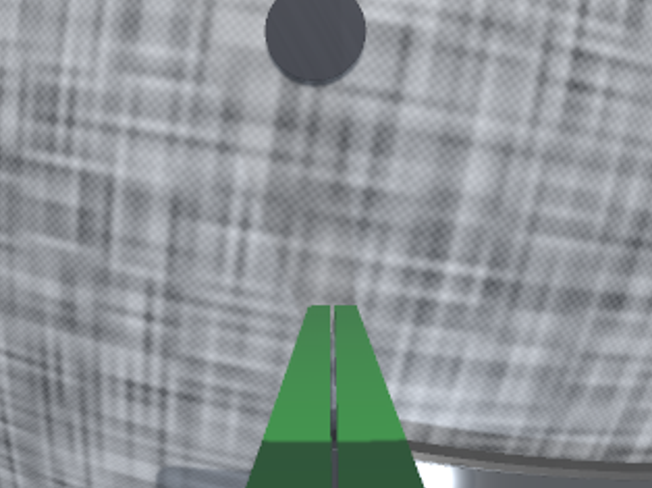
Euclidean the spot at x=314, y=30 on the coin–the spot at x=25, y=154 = 3.2in
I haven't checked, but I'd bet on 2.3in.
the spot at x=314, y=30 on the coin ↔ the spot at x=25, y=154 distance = 3.2in
